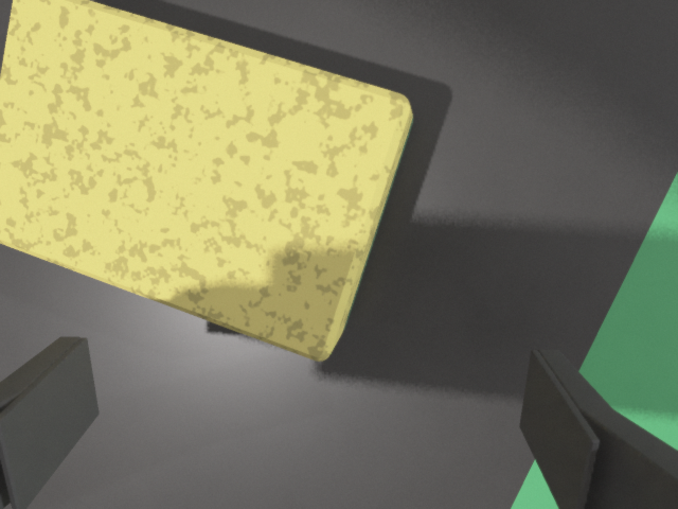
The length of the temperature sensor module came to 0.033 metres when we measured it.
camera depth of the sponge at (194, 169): 0.137 metres
